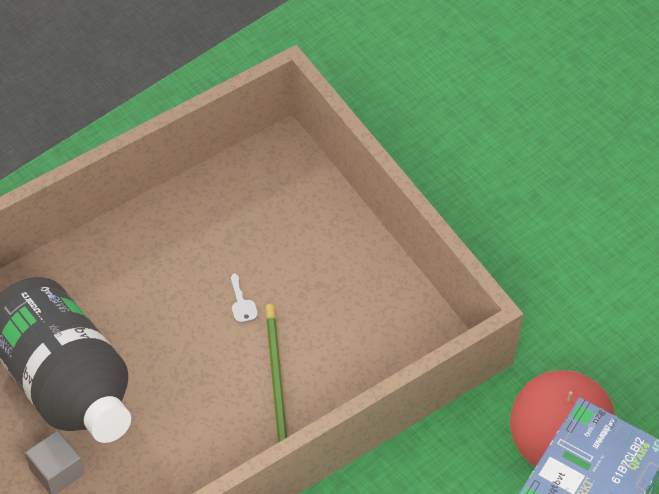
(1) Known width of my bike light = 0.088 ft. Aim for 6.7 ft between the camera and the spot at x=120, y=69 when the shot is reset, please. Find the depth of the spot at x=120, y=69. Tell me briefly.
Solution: About 7.7 ft.
